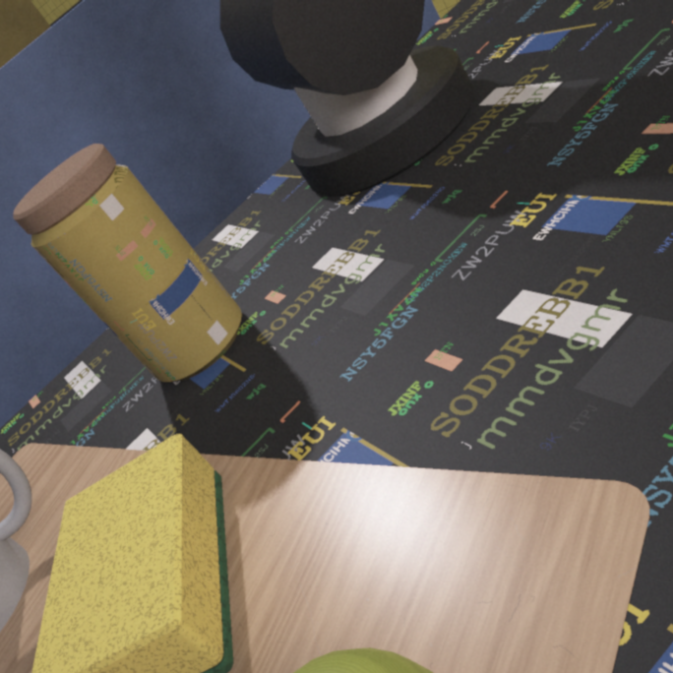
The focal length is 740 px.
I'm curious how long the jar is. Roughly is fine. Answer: That's around 15 cm.
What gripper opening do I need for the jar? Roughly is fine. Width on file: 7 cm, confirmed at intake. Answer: From what you told me, 7 cm.
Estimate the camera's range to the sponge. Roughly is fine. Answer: 29 cm.
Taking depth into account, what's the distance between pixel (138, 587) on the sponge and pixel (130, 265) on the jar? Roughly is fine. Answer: I get 20 cm.
